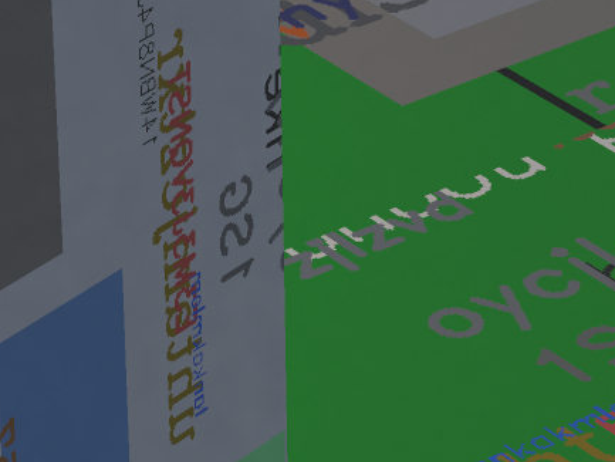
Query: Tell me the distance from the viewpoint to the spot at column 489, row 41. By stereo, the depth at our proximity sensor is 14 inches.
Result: 30.4 inches.
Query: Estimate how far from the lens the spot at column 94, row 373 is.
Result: 19.2 inches.
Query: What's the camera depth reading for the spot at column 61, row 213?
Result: 18.7 inches.
